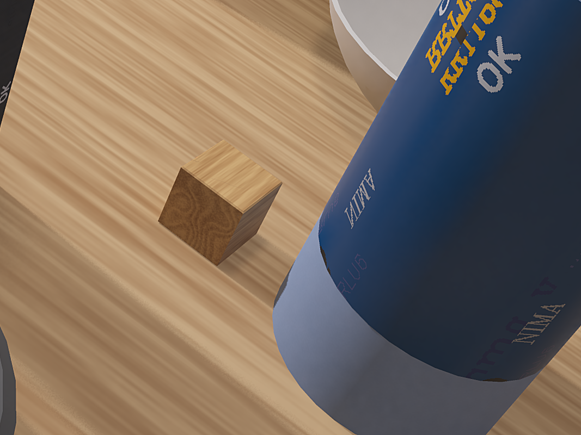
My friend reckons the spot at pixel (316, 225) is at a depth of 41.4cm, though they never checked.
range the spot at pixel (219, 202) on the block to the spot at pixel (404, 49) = 21.1cm
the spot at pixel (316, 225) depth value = 33.5cm
